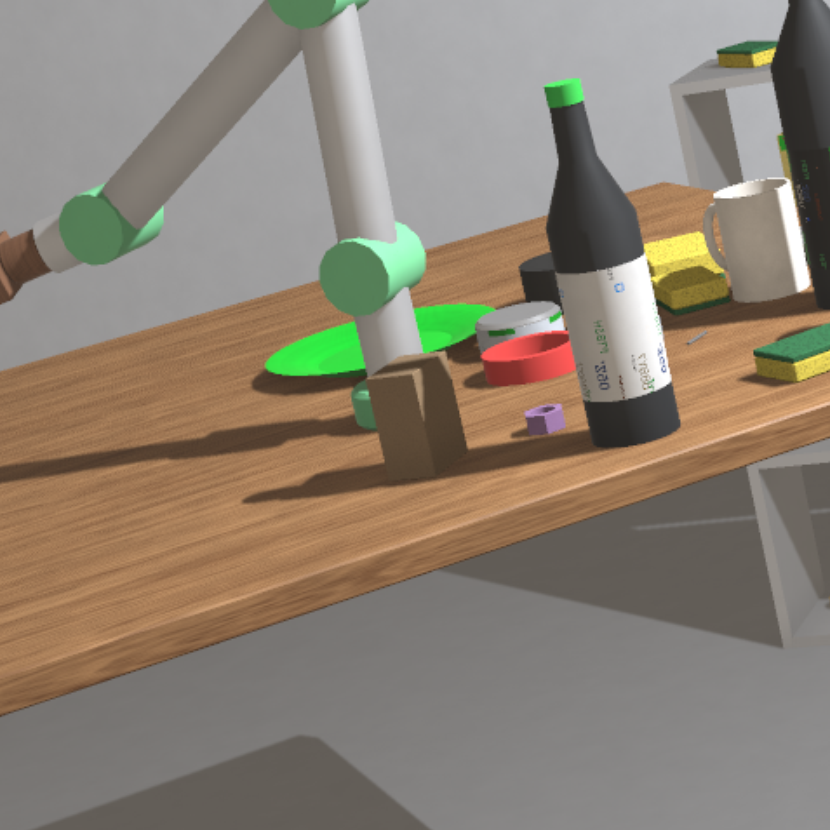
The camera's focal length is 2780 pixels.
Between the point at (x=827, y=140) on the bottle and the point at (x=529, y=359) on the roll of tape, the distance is 34 cm.
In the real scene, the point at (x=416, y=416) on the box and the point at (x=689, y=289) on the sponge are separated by 48 cm, point to point.
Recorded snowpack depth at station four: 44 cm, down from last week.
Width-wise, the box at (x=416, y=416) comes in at 7 cm.
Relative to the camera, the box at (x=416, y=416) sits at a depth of 230 cm.
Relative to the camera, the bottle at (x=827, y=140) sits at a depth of 256 cm.
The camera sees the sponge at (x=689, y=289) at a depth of 272 cm.
